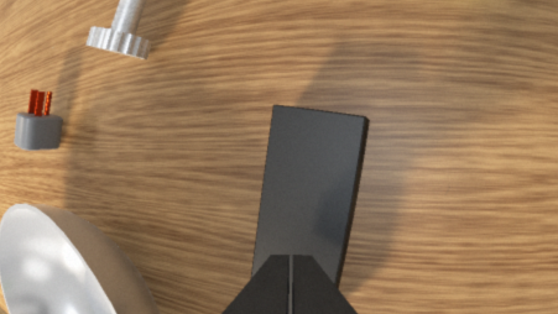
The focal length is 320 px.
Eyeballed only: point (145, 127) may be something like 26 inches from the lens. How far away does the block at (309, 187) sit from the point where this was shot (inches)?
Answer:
~5 inches
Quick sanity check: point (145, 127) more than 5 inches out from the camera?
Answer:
Yes
